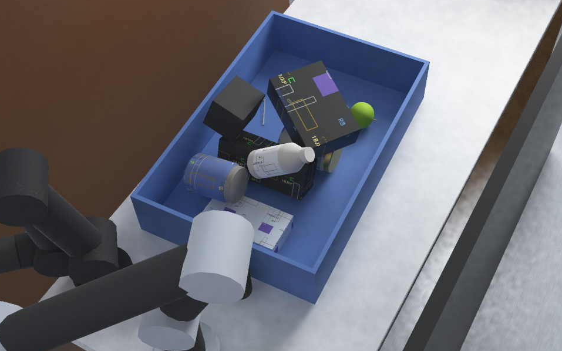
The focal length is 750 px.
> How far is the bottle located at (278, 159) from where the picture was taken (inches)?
About 57.3 in
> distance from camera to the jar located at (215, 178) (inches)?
About 58.8 in
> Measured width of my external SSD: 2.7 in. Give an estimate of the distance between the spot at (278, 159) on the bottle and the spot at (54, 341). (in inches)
About 21.7 in
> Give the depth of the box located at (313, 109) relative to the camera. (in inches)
About 60.6 in
